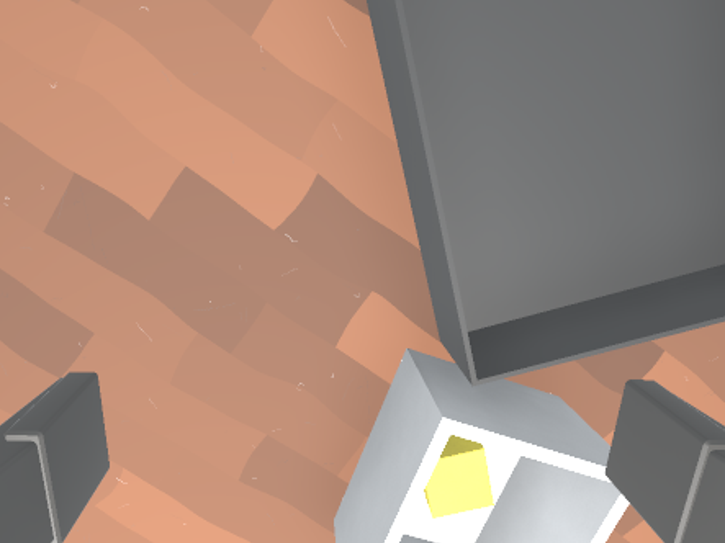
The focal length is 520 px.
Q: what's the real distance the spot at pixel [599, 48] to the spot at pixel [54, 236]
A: Approx. 26.1 cm.
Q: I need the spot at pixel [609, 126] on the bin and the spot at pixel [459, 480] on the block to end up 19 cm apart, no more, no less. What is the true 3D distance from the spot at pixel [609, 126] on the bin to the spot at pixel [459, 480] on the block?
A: Approx. 18.4 cm.
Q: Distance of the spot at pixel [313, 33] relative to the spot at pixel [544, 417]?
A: Approx. 20 cm.
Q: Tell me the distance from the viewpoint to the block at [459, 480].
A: Approx. 26.7 cm.
